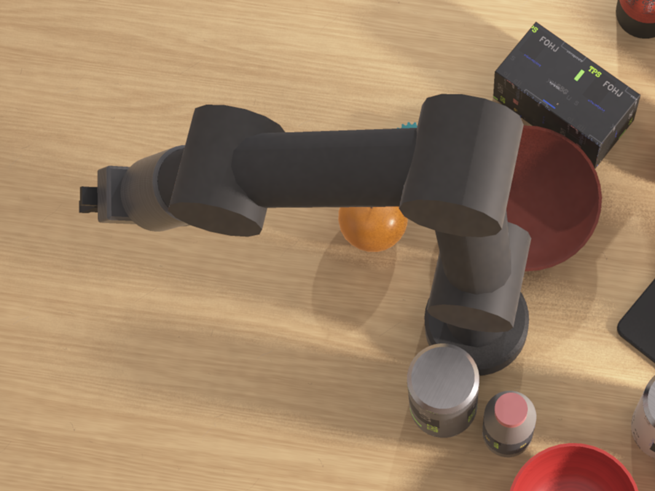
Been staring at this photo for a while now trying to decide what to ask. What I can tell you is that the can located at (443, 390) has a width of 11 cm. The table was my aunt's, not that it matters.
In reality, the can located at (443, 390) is 11 cm wide.
